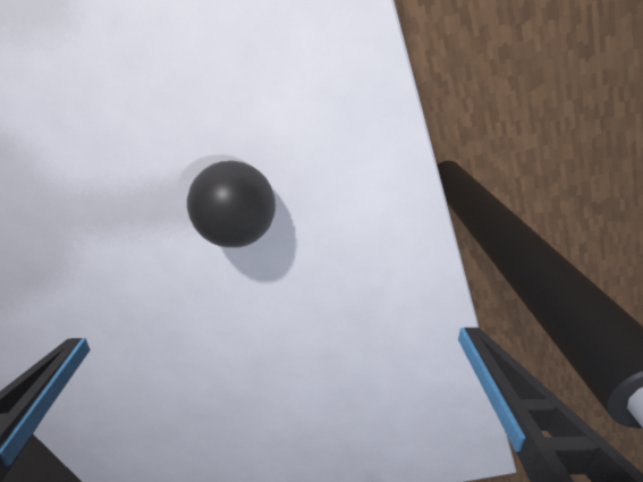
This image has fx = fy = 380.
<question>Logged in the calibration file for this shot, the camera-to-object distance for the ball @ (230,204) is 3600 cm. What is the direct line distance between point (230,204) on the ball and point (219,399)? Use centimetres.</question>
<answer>Somewhere around 28.8 cm.</answer>
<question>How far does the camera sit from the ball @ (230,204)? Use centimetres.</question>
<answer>3600 cm can't be right. It looks like about 27.2 cm.</answer>
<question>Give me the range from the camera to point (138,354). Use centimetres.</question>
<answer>42.5 cm.</answer>
